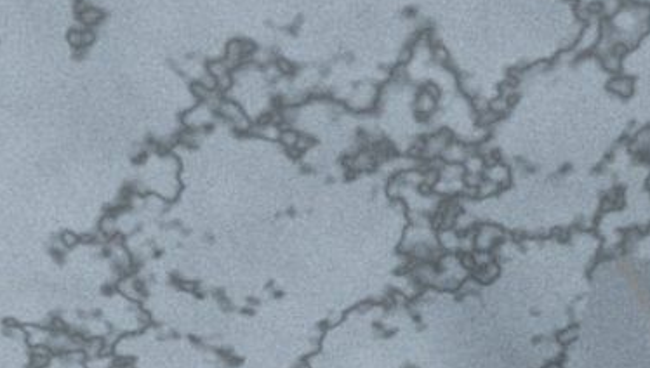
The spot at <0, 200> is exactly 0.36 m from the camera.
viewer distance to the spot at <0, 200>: 0.36 m
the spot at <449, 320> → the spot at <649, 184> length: 0.1 m
